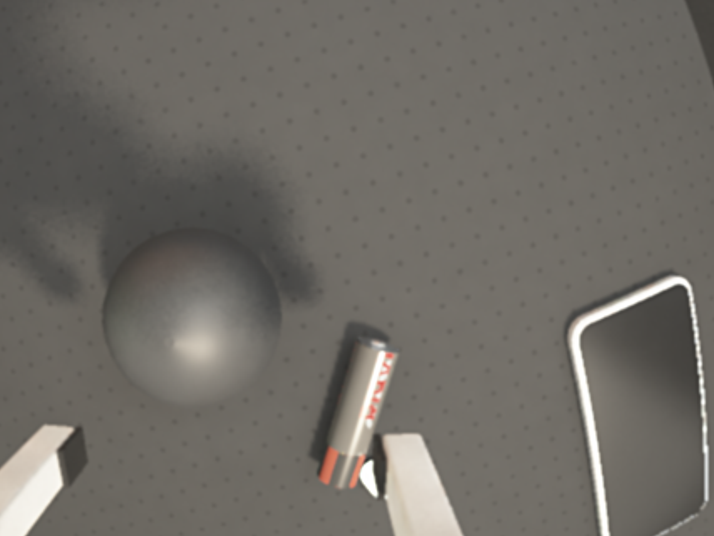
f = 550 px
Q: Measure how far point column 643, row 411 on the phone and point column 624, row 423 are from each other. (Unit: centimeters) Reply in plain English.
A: Going straight from point column 643, row 411 on the phone to point column 624, row 423 covers 1.2 centimeters.
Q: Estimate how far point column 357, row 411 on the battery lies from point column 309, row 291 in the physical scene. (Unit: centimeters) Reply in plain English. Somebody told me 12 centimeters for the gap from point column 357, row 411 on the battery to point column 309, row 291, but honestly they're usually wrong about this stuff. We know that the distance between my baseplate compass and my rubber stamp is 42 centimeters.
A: Between point column 357, row 411 on the battery and point column 309, row 291, the distance is 5.4 centimeters.
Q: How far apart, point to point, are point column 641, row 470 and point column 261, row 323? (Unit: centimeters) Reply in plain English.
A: Going straight from point column 641, row 470 to point column 261, row 323 covers 21.4 centimeters.
